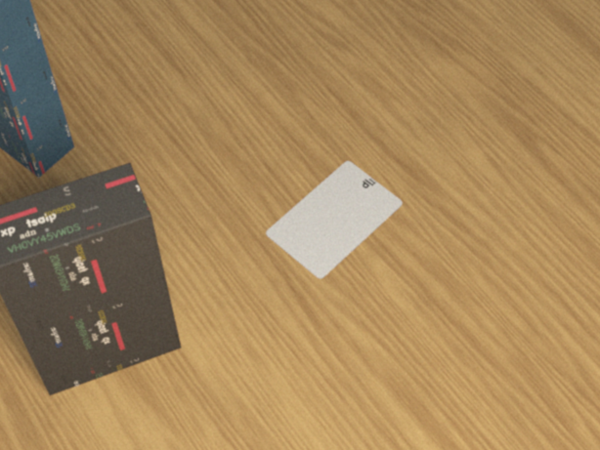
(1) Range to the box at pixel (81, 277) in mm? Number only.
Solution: 659
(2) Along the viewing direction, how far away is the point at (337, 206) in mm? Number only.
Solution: 832
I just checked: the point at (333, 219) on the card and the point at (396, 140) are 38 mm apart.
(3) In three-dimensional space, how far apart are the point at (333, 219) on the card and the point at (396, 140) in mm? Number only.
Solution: 38
